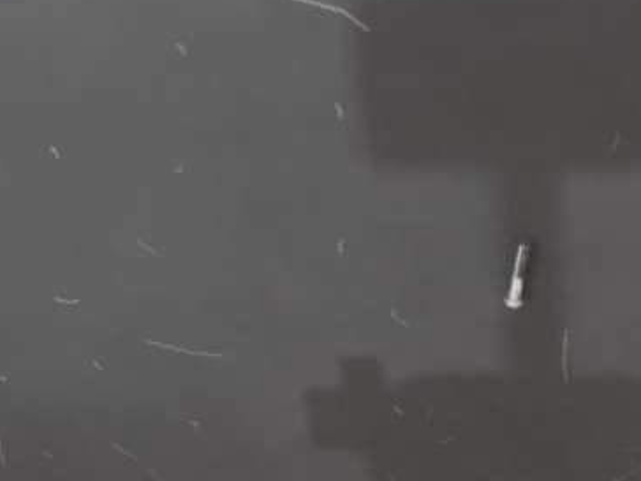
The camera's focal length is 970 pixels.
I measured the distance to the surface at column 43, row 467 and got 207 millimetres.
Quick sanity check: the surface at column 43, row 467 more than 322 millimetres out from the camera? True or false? false
